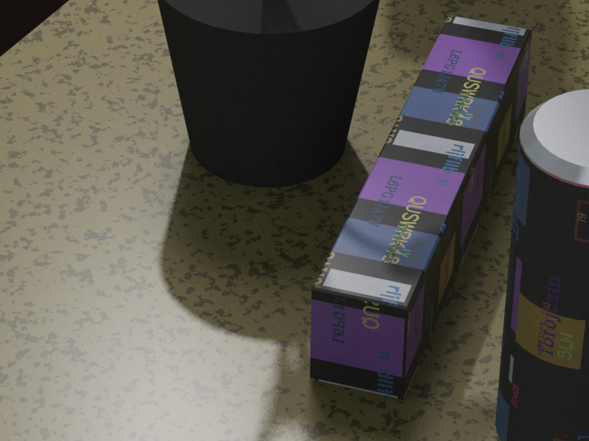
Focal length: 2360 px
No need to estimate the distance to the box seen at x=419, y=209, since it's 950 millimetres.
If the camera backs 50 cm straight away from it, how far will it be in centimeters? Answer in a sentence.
That comes to 145 cm.
